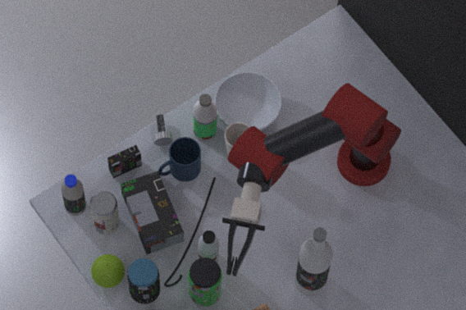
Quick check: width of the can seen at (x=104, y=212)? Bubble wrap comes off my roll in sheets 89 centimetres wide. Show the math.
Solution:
Distance from the camera: about 345.7 cm
Edges: (91, 215), (117, 210)
Size in pixels = sqrt((117 - 91)^2 + (215 - 210)^2) = 26 px
Focal length: about 1450 px
True size = distance from the camera * size in pixels / focal length = 345.7 * 26 / 1450 = 6.2 cm
